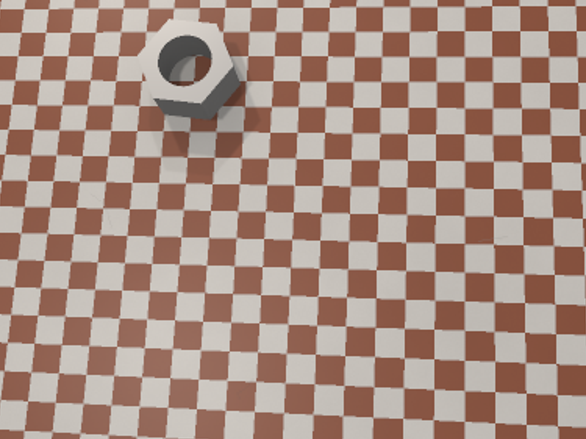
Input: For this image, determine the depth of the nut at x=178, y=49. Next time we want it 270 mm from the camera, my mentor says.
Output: 307 mm
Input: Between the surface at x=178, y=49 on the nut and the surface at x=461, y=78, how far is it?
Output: 109 mm
